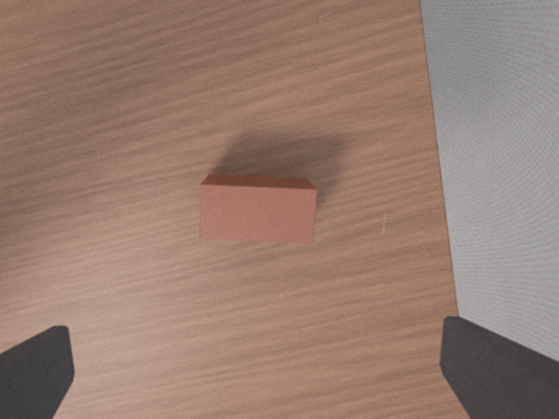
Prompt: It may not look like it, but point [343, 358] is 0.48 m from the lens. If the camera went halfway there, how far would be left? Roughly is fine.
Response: Going by the figure you gave, it's 0.24 m.

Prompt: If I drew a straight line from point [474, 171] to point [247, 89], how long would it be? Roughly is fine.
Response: Straight line: 1.51 m.

